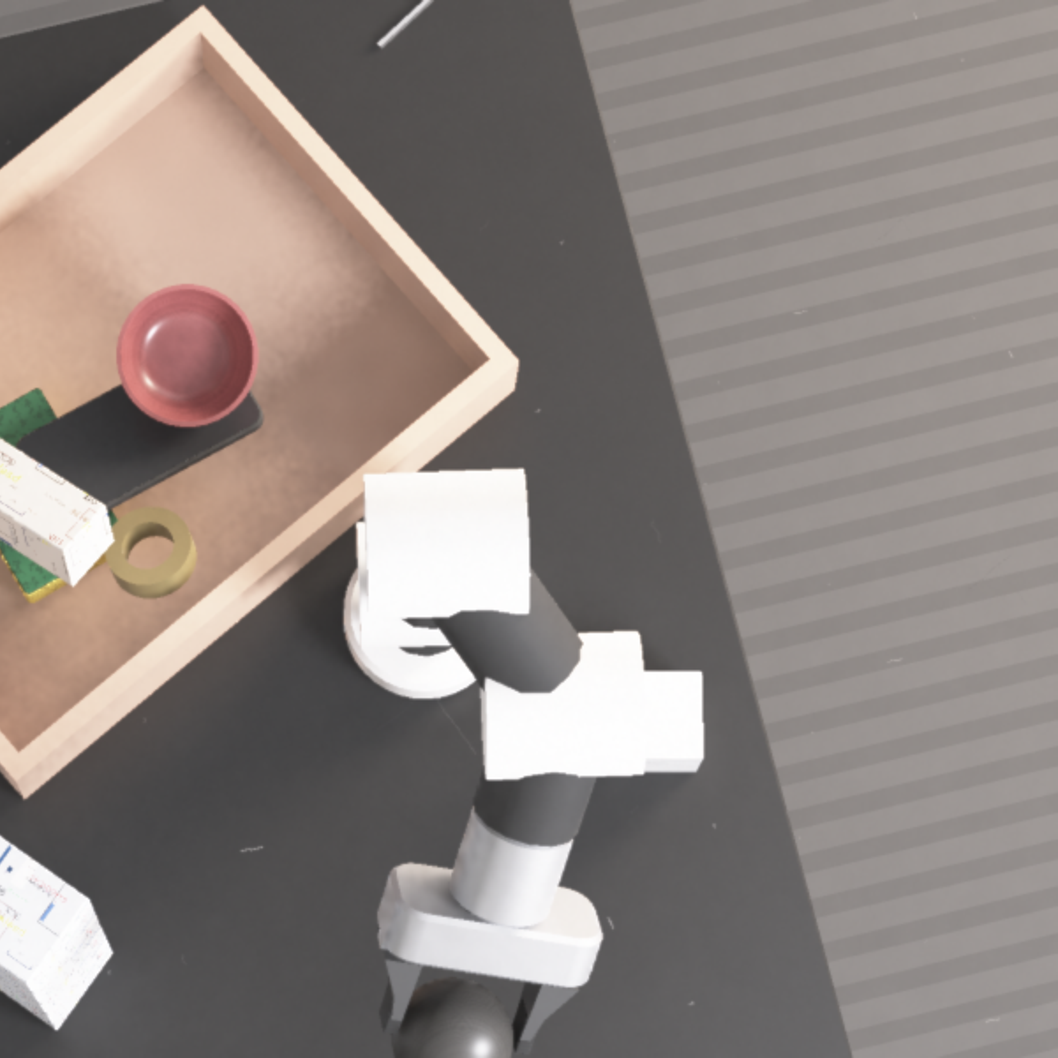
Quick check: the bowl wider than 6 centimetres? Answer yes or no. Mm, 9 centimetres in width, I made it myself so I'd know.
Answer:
yes
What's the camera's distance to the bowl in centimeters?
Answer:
288
